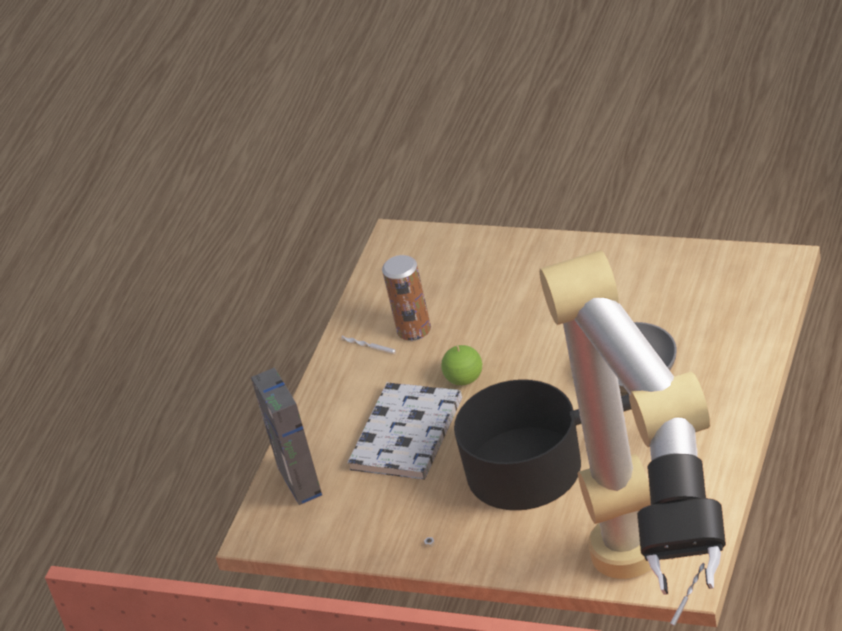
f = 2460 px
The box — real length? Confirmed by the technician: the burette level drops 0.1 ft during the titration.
Maybe 0.7 ft.

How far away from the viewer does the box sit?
About 11.3 ft from the camera.

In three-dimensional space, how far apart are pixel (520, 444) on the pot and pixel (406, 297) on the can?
It comes to 1 ft.

